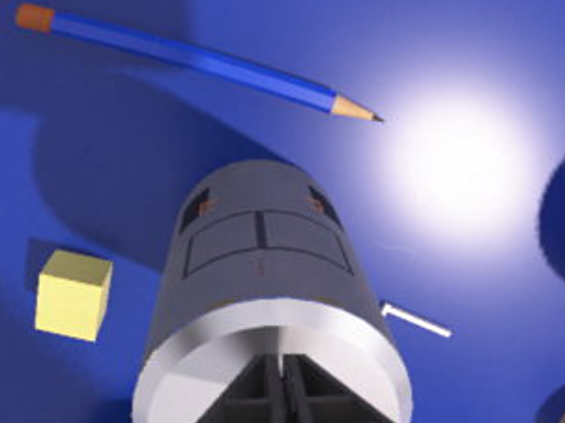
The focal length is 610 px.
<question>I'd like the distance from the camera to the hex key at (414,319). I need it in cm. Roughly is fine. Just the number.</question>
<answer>26</answer>
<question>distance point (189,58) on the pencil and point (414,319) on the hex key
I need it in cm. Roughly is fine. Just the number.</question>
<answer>14</answer>
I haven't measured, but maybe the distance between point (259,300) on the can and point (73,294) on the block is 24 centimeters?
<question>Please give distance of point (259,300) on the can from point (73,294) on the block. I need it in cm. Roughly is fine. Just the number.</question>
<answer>12</answer>
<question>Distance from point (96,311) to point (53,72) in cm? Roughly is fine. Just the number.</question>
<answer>9</answer>
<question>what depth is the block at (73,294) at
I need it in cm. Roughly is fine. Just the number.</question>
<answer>22</answer>
